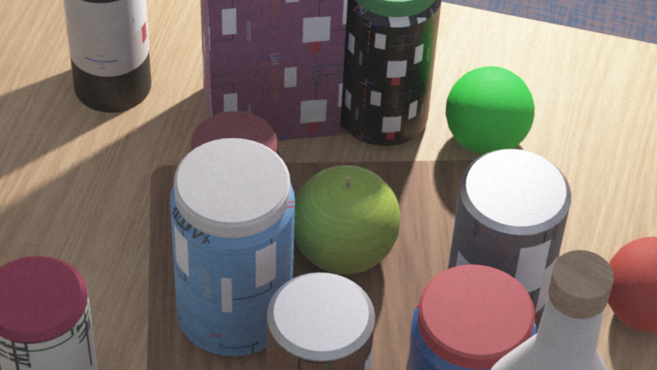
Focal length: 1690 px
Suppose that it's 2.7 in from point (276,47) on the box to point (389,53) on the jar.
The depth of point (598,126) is 43.5 in.
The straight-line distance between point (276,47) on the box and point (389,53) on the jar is 2.7 in.
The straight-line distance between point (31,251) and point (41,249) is 0.2 in.
